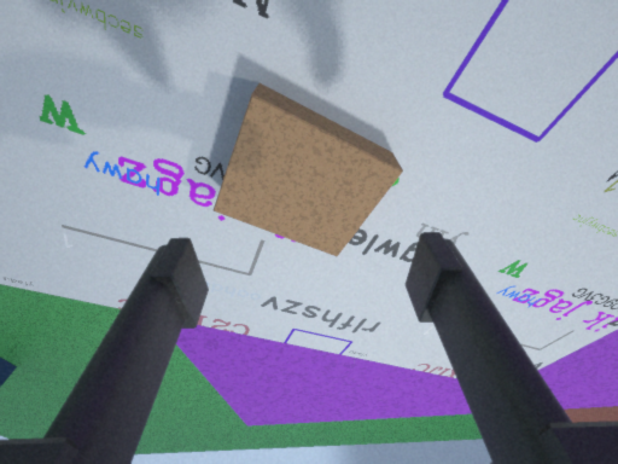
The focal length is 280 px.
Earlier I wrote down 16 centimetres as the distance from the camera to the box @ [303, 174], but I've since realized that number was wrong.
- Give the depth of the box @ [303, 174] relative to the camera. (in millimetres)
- 153 mm
